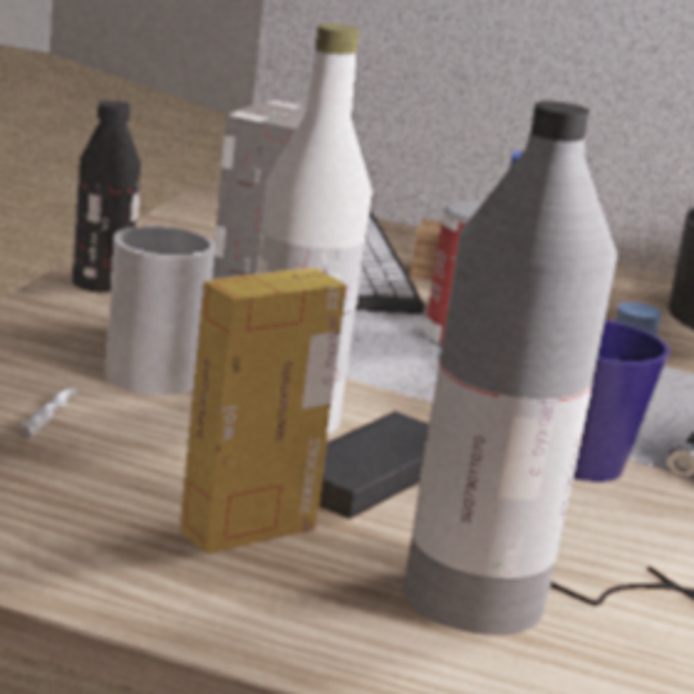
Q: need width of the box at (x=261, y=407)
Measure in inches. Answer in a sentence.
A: My estimate is 3.7 inches.
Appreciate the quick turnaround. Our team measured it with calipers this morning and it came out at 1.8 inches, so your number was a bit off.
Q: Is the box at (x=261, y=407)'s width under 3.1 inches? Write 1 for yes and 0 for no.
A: 1
